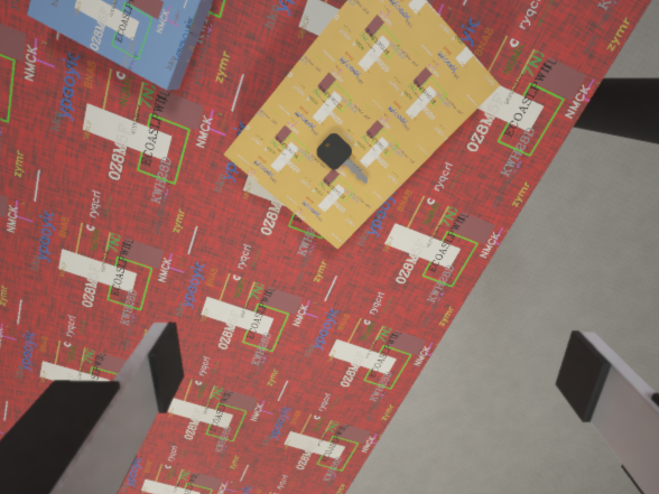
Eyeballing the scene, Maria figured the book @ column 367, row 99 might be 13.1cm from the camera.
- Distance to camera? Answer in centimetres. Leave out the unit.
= 34.5
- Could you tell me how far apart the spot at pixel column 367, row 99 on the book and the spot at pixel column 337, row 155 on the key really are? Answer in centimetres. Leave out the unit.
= 5.4
